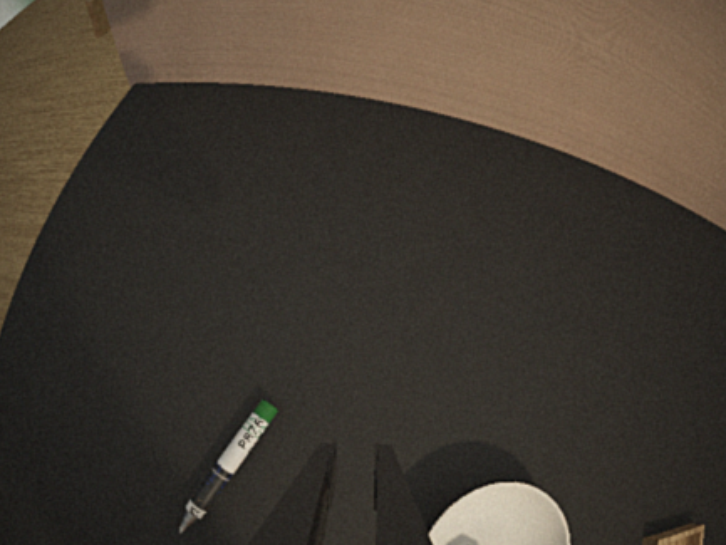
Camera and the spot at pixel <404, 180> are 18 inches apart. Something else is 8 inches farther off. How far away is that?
26 inches.
